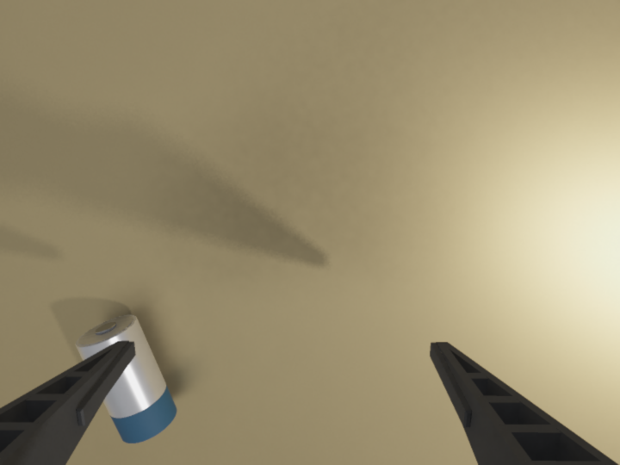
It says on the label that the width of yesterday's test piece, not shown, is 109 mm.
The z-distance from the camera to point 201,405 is 218 mm.
